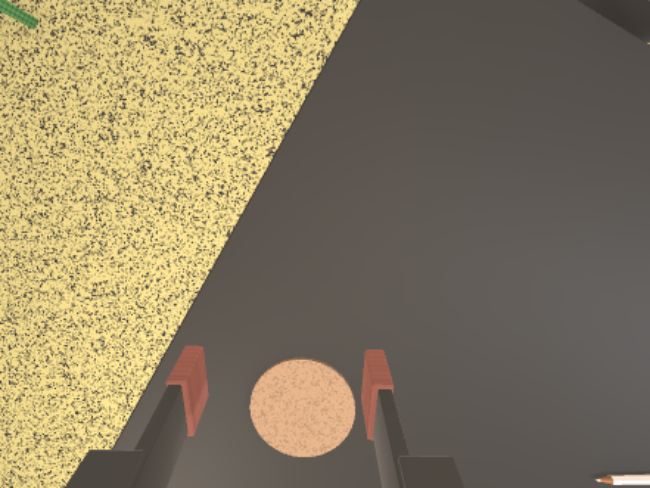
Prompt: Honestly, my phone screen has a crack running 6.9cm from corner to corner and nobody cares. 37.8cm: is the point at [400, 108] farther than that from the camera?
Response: No.

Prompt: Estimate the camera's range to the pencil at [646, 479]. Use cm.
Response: Approximately 31.6cm.

